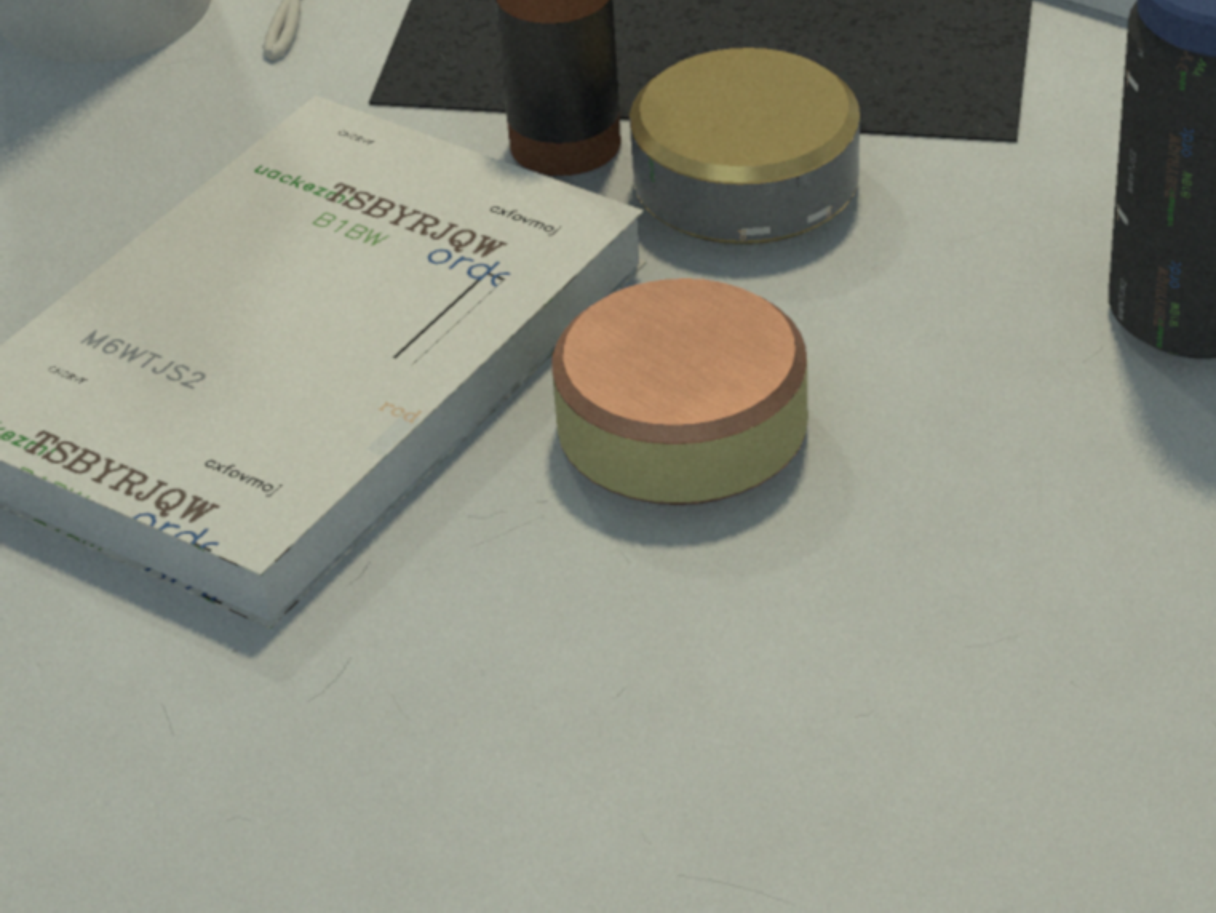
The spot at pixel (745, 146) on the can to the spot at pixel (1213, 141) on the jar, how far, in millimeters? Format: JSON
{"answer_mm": 186}

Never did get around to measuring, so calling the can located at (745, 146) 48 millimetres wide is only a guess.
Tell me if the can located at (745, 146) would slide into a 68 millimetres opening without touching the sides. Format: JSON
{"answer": false}

